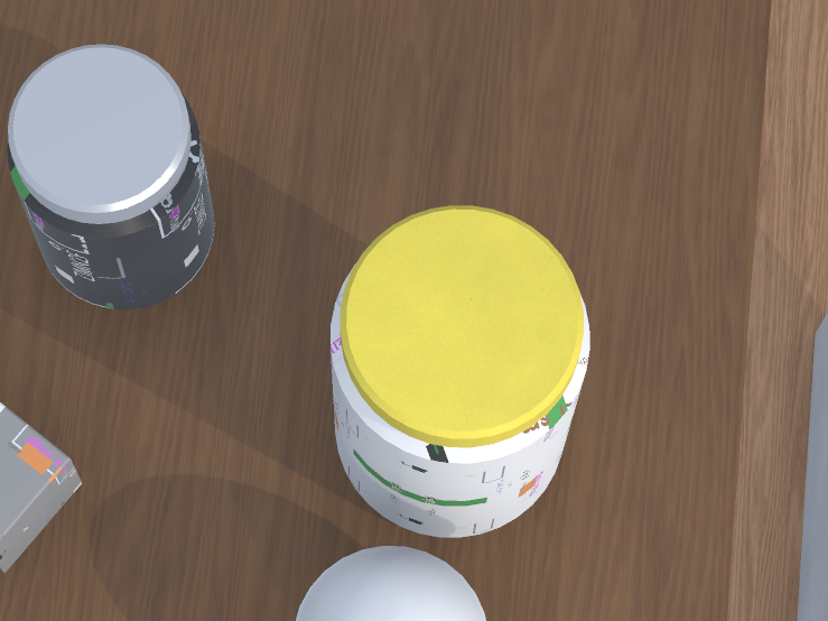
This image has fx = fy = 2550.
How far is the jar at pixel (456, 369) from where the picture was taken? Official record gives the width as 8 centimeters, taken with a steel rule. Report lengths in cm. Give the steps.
Physical size = 8.0 cm (given)
Edges: (332, 371), (585, 371)
Apparent size = 585 - 332 = 253 px
Depth = focal length * physical size / apparent size = 2550 * 8.0 / 253 = 80.6 cm
